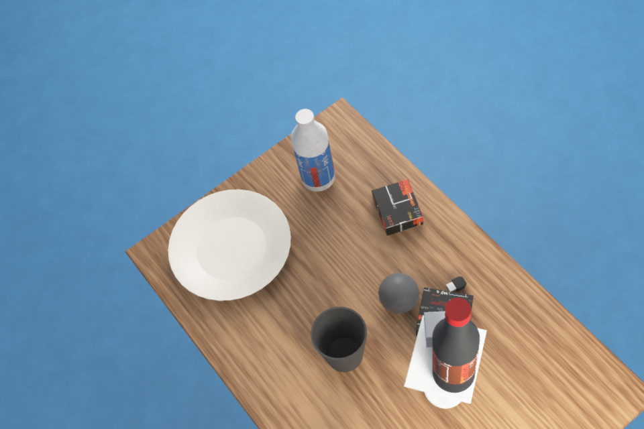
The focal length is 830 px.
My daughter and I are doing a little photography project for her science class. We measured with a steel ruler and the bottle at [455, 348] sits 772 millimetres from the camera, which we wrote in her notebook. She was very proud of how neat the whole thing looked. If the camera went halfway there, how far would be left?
386 millimetres

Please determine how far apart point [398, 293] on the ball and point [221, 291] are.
234 millimetres

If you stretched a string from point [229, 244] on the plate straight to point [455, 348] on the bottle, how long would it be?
430 millimetres

